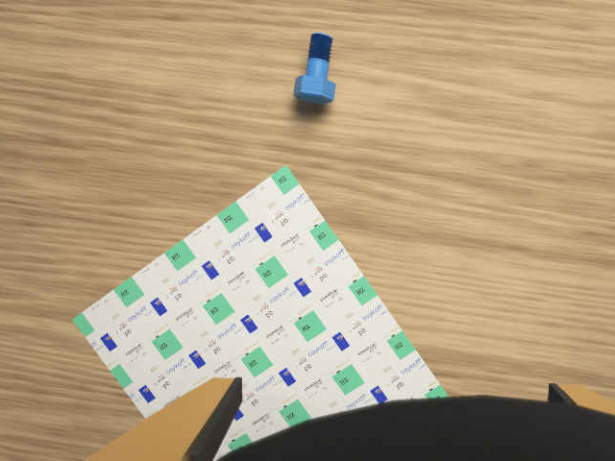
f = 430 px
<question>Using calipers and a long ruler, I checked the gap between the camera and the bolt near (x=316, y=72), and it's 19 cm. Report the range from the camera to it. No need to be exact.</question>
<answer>19 cm</answer>
